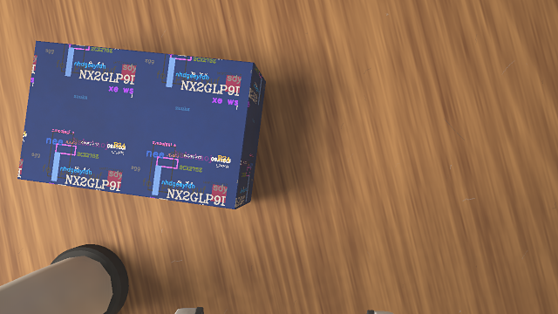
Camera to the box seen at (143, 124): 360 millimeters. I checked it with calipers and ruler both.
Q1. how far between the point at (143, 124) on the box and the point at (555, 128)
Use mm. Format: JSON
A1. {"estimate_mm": 407}

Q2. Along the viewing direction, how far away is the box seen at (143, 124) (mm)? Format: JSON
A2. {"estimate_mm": 360}

